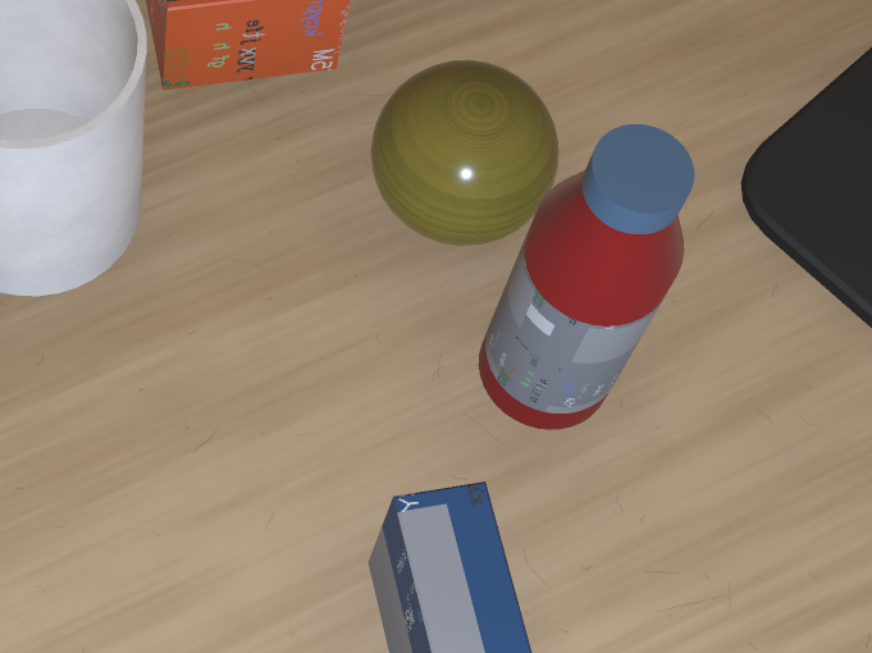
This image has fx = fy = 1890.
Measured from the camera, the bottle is 0.573 metres away.
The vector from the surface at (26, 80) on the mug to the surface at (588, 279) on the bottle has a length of 0.23 metres.
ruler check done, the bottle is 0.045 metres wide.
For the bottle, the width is 0.045 metres.
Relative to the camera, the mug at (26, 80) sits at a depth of 0.699 metres.
